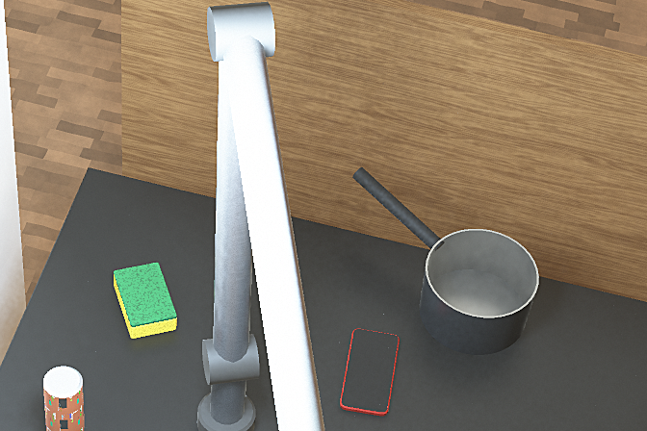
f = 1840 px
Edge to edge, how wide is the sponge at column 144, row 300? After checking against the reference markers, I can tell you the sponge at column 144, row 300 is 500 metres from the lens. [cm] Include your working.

500 metres can't be right, so I'll go by the picture.
Depth ≈ 271.5 cm
Endpoints: (122, 307), (167, 292)
Size in pixels = √((167 − 122)² + (307 − 292)²) = 47 px
Actual size = depth × size in pixels ÷ focal length = 271.5 × 47 ÷ 1840 = 6.9 cm
